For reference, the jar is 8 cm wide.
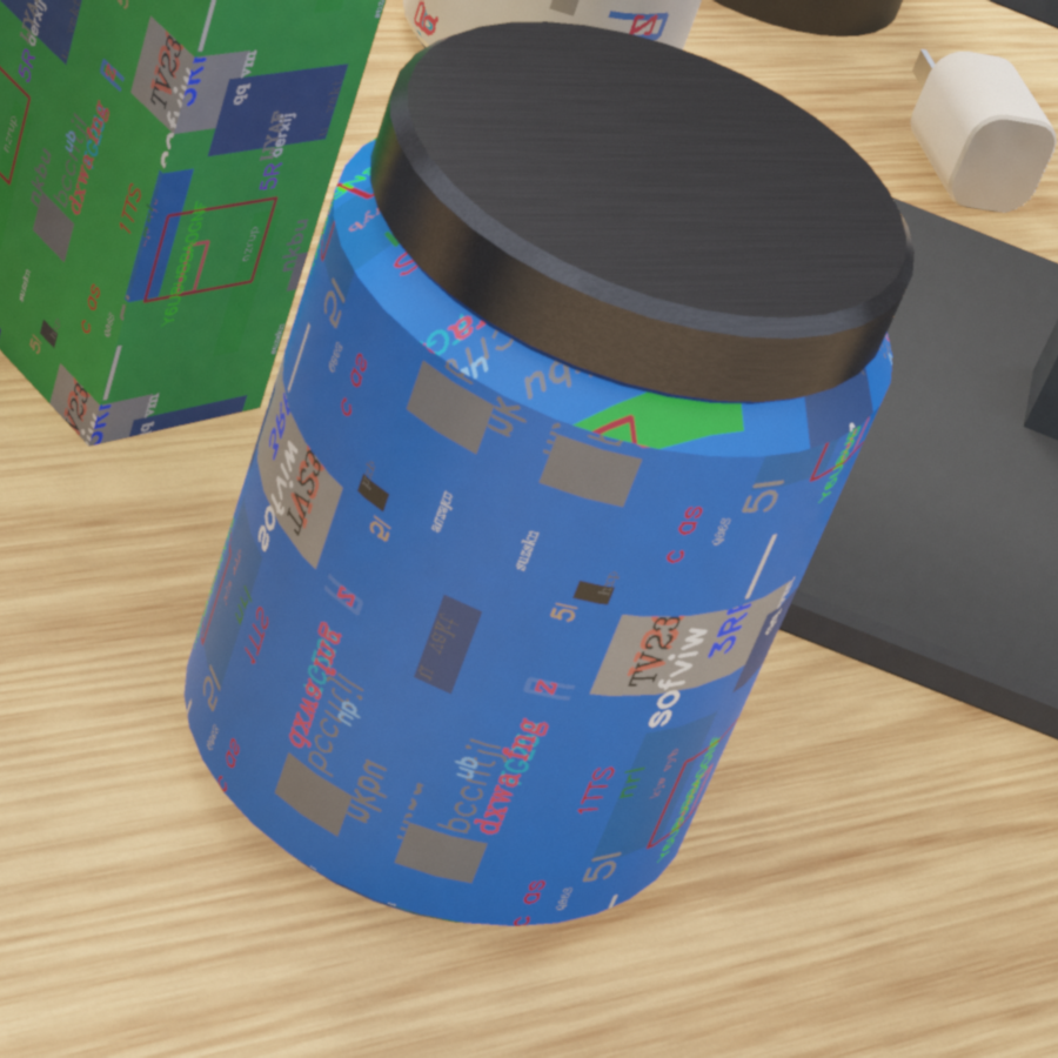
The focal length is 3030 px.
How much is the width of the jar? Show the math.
True size = 8.0 cm (as stated)
There's nothing to calculate: the width is 8.0 cm.
